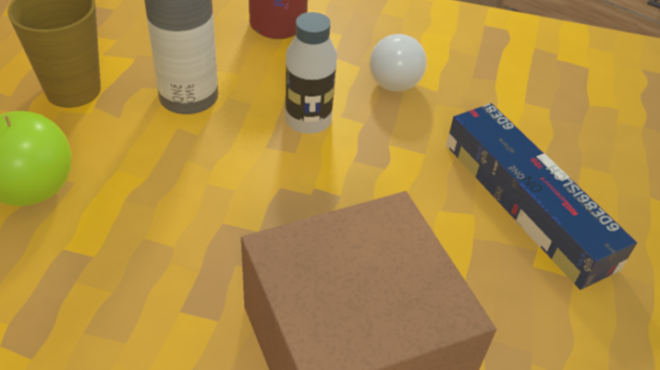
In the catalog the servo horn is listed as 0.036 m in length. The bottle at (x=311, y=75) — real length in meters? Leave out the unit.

0.116

